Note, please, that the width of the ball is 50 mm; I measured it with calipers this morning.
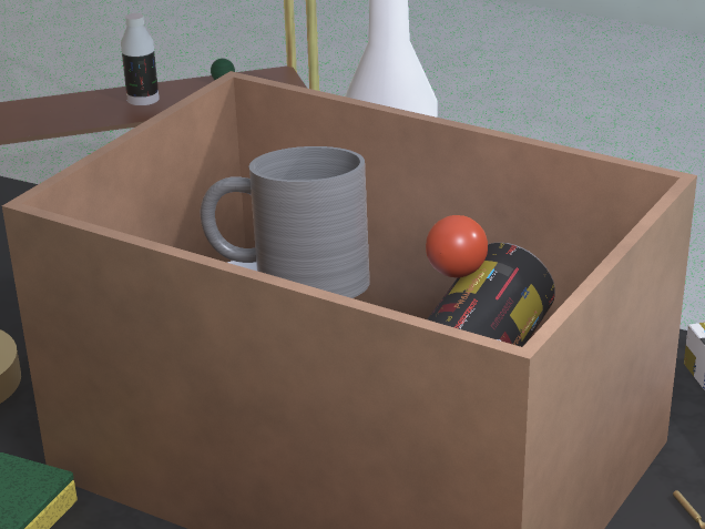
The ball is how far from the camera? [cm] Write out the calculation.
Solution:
Actual span = 5.0 cm (from the question)
Endpoints: (426, 246), (487, 246)
Span in the image = 487 - 426 = 61 px
Focal length: about 1520 px
Depth = focal length * actual span / span in the image = 1520 * 5.0 / 61 = 124.6 cm
